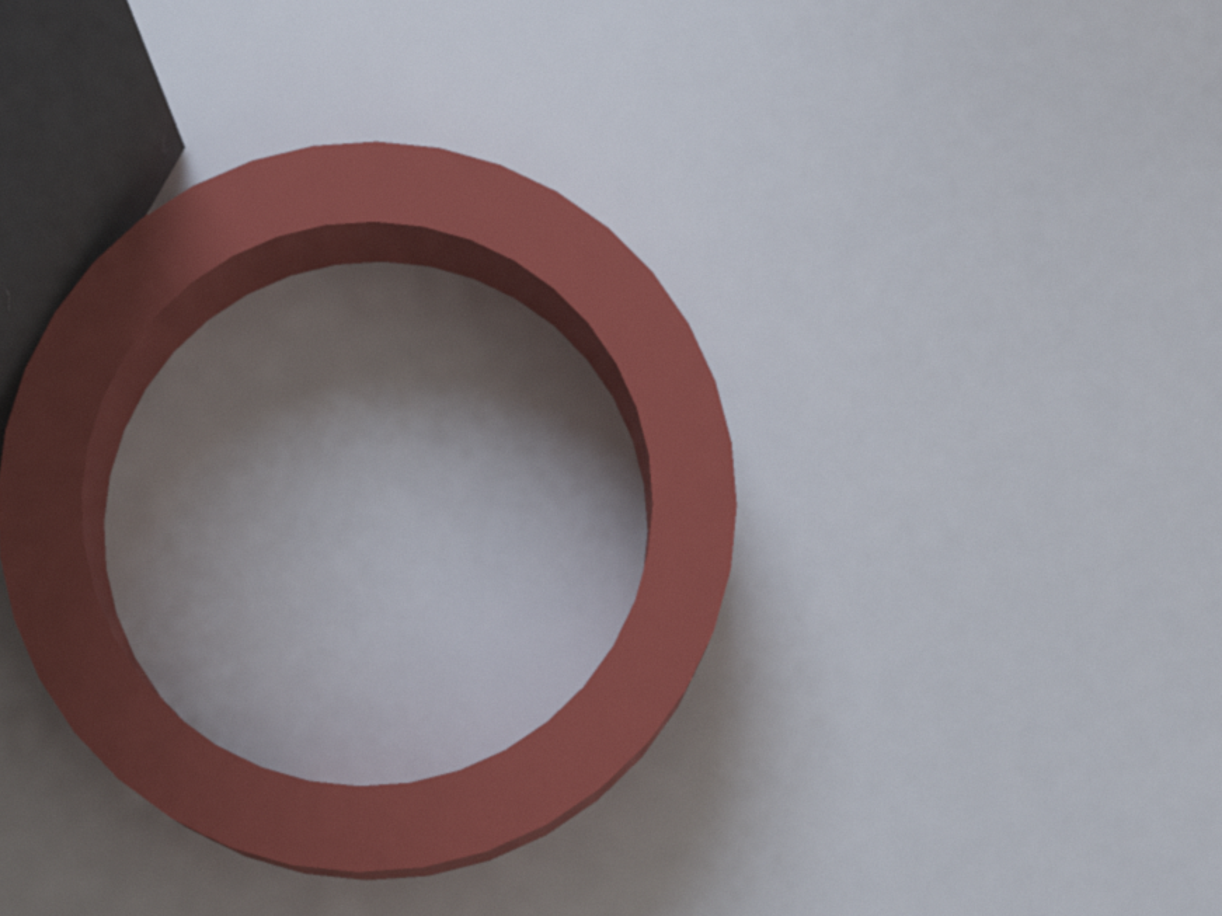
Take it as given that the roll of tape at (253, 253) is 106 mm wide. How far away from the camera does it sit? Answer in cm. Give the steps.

Real span = 10.6 cm (from the question)
Edge pixels: (39, 343), (694, 671)
Span in pixels = sqrt((694 - 39)^2 + (671 - 343)^2) = 733 px
Focal length ≈ 3360 px
Distance from the camera = focal length * real span / span in pixels = 3360 * 10.6 / 733 = 48.6 cm
